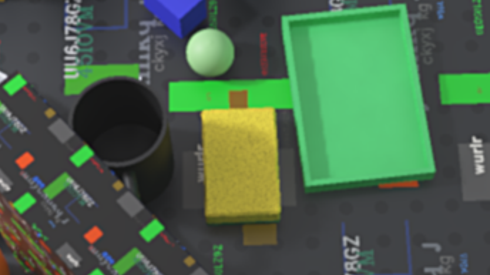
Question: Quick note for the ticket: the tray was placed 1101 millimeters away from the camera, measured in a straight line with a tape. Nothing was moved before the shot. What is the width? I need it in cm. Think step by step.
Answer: Distance from the camera = 110.1 cm (from the question)
Endpoints: (294, 106), (420, 89)
Apparent size = √((420 - 294)² + (106 - 89)²) = 127 px
Focal length ≈ 1310 px
Actual size = distance from the camera · apparent size / focal length = 110.1 · 127 / 1310 = 10.7 cm
